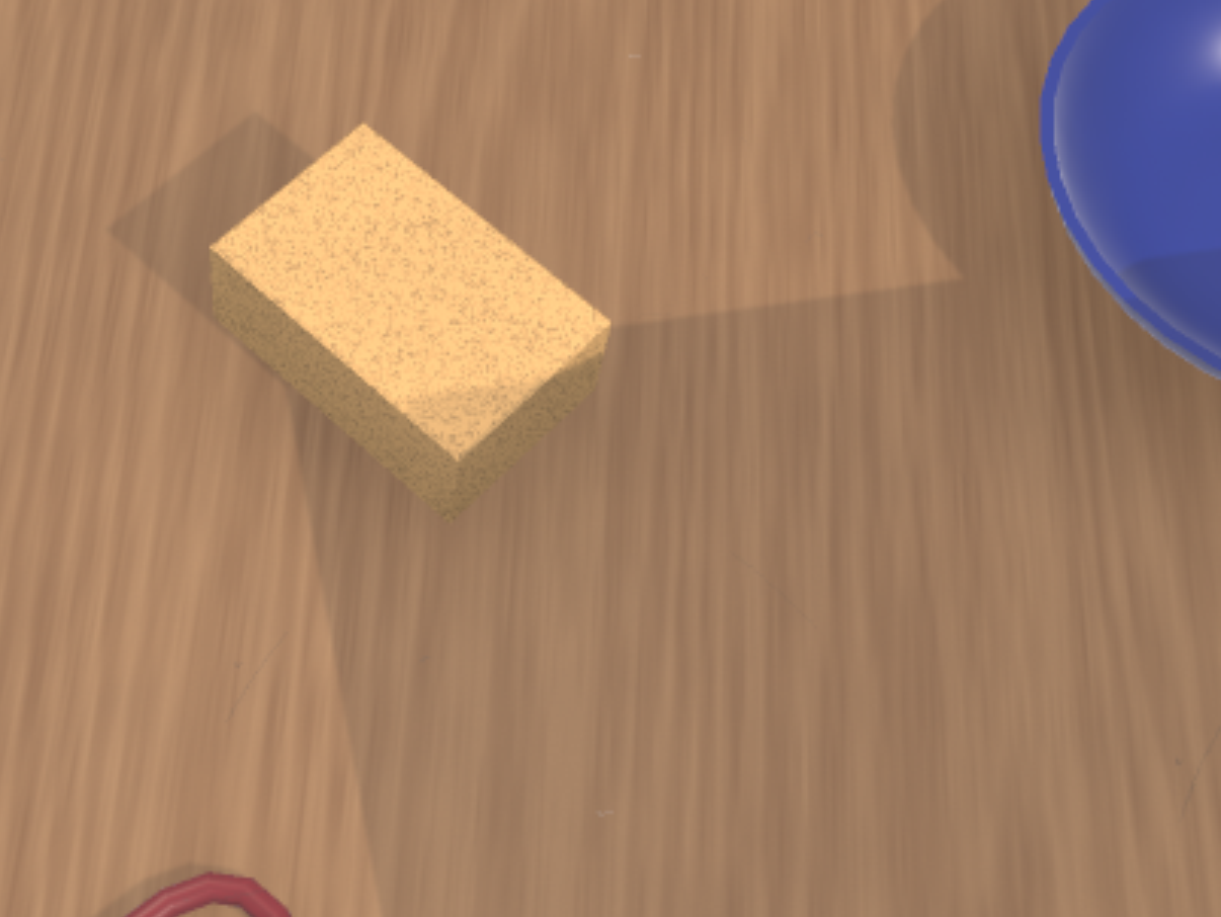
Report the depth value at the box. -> 0.45 metres
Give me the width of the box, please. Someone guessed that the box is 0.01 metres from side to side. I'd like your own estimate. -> 0.05 metres
